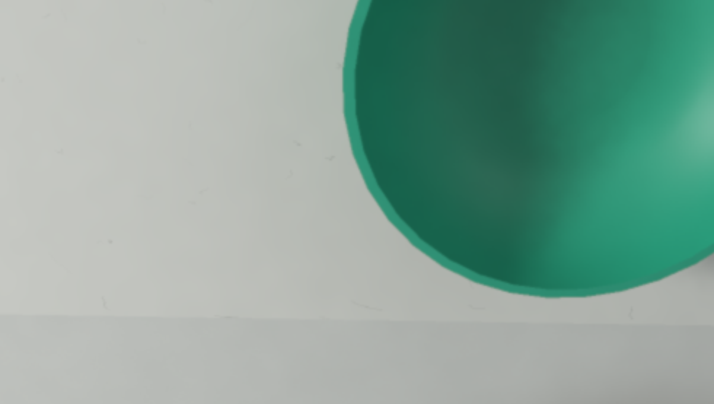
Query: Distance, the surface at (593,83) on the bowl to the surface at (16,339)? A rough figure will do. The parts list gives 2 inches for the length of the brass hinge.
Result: That's roughly 8 inches.
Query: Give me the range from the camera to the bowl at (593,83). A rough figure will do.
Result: About 9 inches.
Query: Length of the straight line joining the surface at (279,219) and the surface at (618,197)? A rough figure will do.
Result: 4 inches
